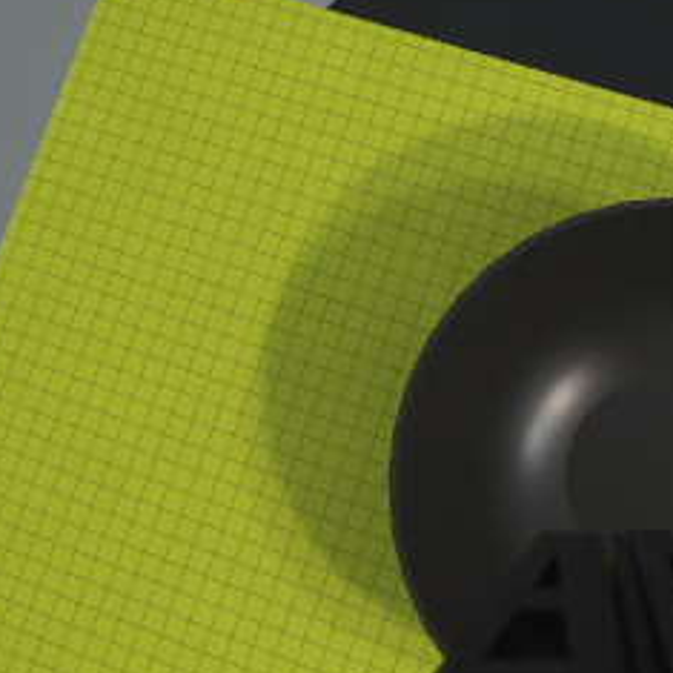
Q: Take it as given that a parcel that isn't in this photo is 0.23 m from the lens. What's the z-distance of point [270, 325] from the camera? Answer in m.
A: About 0.455 m.
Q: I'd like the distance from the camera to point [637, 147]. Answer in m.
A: About 0.422 m.
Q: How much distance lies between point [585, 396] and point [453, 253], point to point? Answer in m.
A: About 0.083 m.
